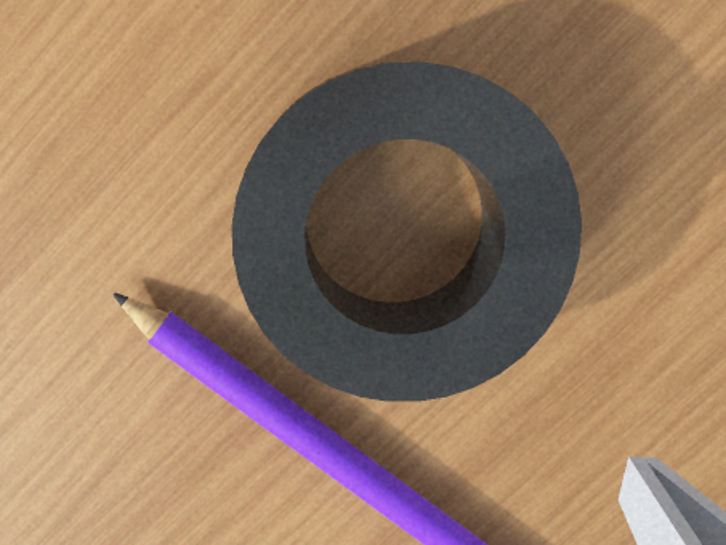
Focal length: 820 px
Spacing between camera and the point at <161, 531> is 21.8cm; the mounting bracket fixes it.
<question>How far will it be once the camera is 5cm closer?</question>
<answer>16.8cm</answer>
